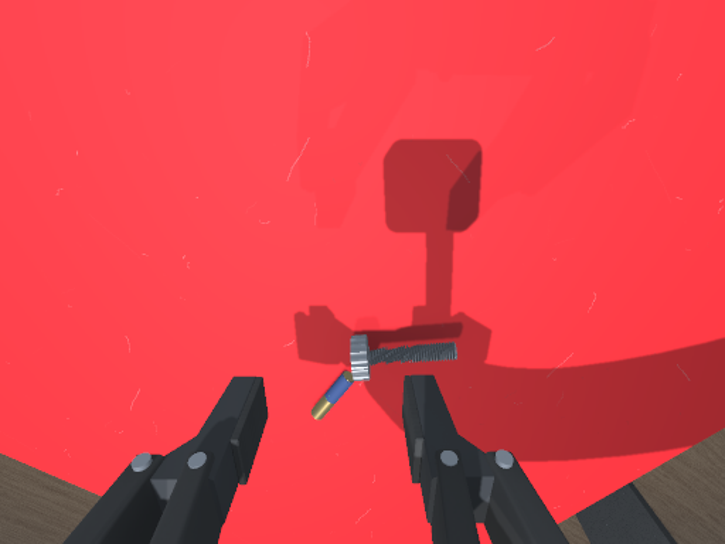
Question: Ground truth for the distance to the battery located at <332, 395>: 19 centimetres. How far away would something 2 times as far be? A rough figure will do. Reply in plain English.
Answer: Going by the figure you gave, it's 38 centimetres.

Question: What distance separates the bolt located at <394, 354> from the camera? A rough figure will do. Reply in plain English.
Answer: The depth is 17 centimetres.

